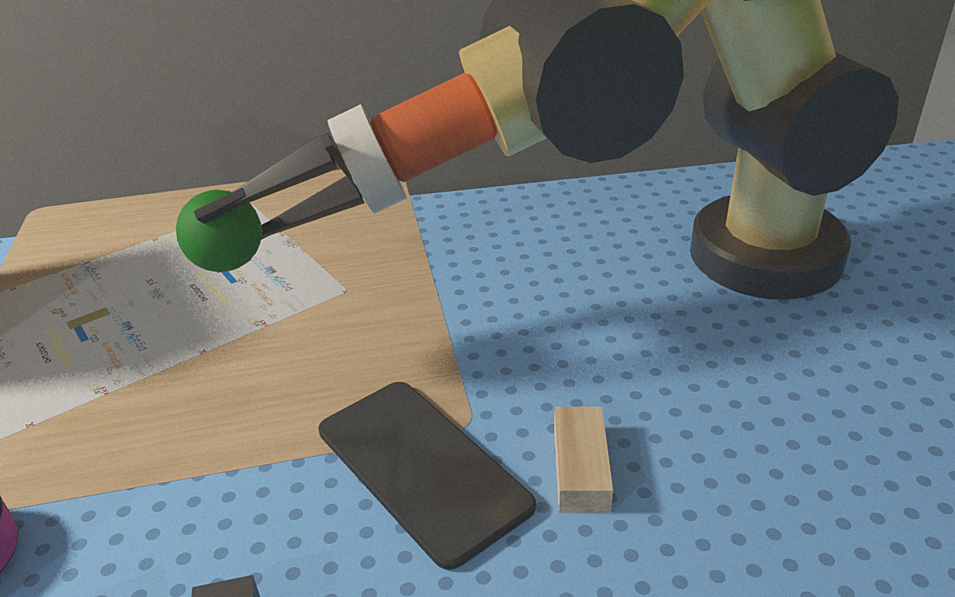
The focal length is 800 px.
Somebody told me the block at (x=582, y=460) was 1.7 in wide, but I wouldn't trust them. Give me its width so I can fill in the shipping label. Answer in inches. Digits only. 1.3
